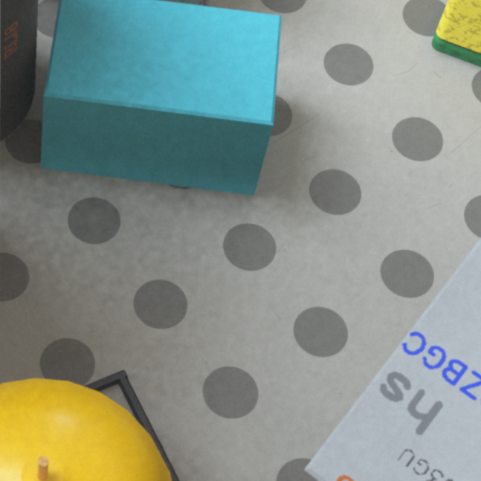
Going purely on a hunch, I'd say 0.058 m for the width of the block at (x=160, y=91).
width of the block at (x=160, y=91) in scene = 0.066 m
